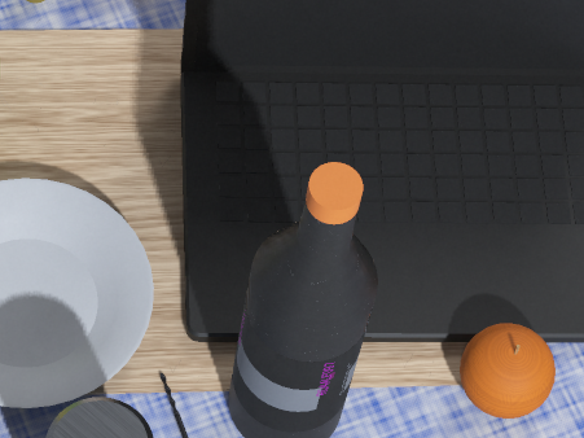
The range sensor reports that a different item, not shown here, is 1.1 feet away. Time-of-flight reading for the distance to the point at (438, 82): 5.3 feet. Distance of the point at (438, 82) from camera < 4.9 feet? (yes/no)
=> No.
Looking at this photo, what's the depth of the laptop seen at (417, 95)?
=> 5.3 feet.
